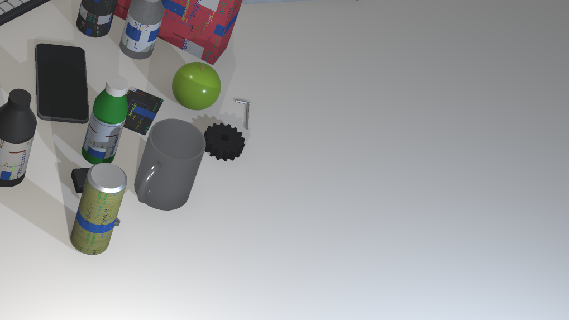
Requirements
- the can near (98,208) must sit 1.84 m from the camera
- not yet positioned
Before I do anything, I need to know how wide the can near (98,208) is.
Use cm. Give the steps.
Distance: about 212.0 cm
Edge pixels: (79, 203), (117, 214)
Apparent span = sqrt((117 - 79)^2 + (214 - 203)^2) = 40 px
Focal length: about 1620 px
True span = distance * apparent span / focal length = 212.0 * 40 / 1620 = 5.2 cm
